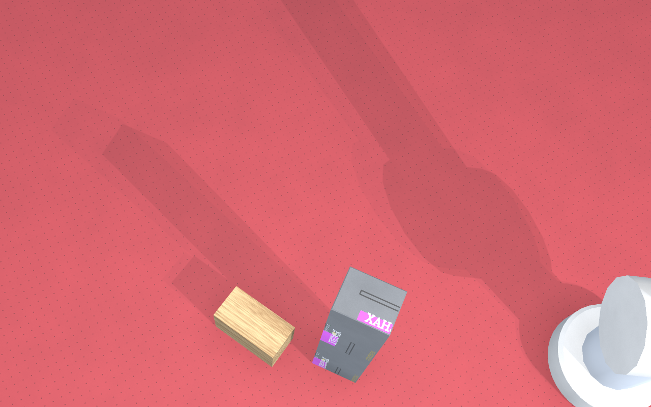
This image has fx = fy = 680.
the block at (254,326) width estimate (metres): 0.044
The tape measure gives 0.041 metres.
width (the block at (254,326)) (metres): 0.041
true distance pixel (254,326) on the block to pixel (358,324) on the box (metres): 0.161
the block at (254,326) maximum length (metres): 0.07
